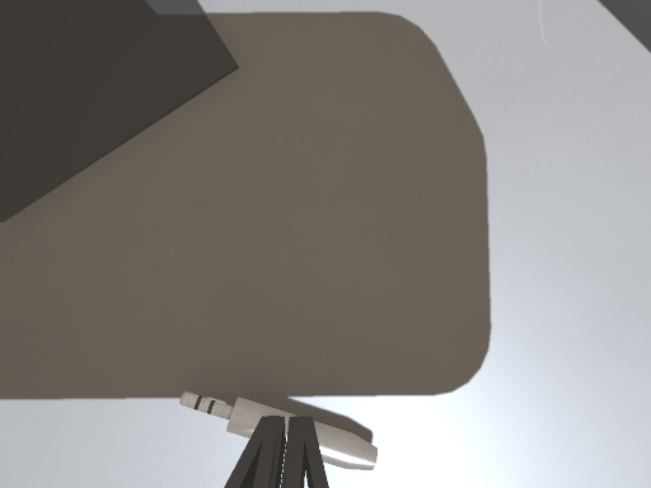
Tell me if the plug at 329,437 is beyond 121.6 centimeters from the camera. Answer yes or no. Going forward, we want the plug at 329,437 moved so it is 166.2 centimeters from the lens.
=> no
